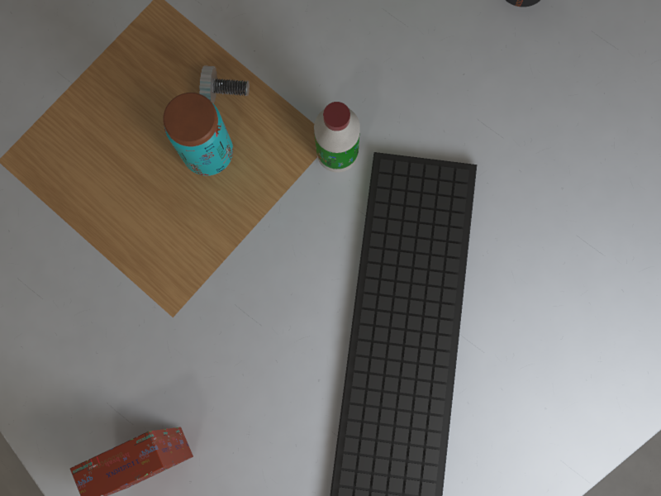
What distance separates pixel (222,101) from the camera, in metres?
Its depth is about 1.084 m.

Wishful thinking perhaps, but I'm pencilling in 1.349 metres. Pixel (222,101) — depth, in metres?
Somewhere near 1.084 m.

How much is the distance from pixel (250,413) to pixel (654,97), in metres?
Around 0.648 m.

